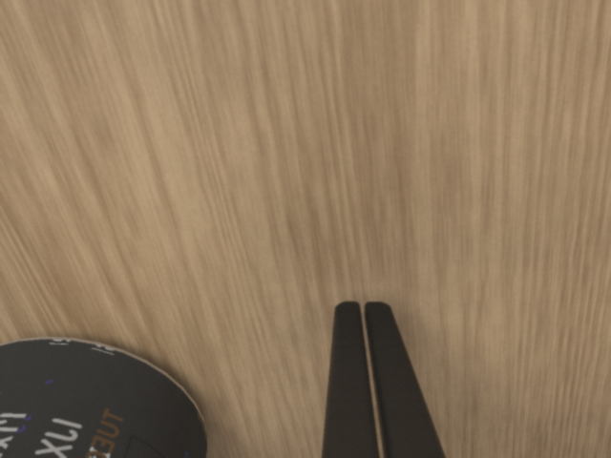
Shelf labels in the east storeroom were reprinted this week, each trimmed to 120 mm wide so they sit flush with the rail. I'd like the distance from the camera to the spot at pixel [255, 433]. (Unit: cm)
14.4 centimeters
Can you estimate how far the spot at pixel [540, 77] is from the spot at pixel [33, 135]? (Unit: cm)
10.7 centimeters
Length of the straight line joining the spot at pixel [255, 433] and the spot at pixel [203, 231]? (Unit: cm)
7.1 centimeters
